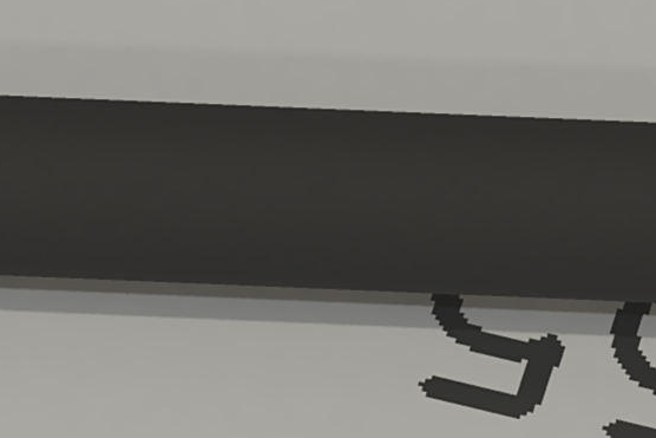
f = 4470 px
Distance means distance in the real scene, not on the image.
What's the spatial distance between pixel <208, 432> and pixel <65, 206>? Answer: around 3.6 centimetres
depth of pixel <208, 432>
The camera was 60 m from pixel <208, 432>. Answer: Roughly 60.5 centimetres. The 60 m figure must have the wrong number or unit.
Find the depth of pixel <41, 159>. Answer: around 60.2 centimetres
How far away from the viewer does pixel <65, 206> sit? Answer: around 60.1 centimetres
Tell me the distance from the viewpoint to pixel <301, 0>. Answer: around 64.9 centimetres
